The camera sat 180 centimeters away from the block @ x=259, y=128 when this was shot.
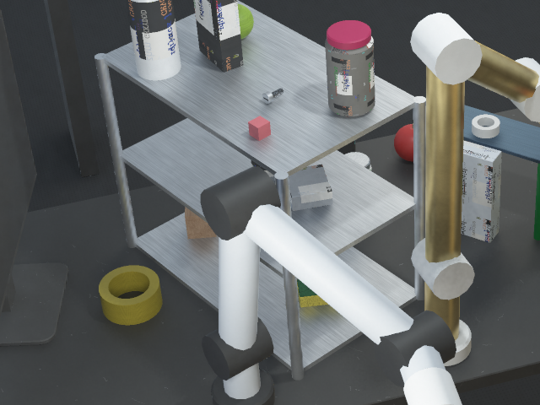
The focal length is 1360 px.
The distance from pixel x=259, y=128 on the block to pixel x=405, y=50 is 202 centimeters.
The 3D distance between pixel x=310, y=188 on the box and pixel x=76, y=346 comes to 43 centimeters.
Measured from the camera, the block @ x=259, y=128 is 180 centimeters away.
